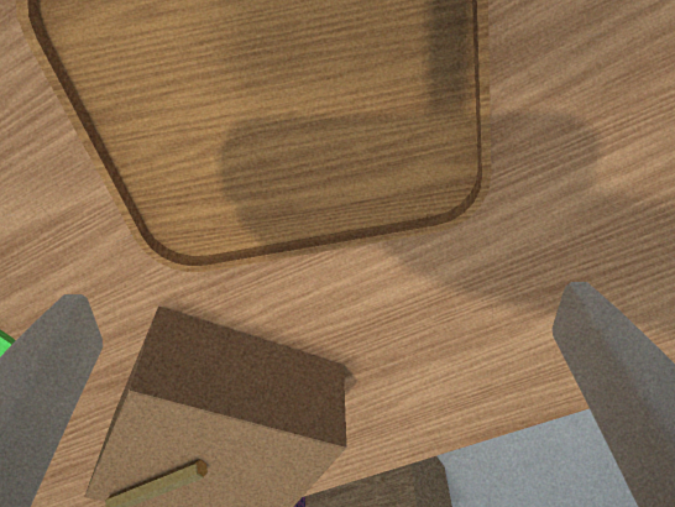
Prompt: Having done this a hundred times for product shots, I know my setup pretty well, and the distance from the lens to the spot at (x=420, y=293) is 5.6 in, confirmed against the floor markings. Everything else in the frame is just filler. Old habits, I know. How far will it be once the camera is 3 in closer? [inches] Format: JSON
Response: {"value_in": 2.6}

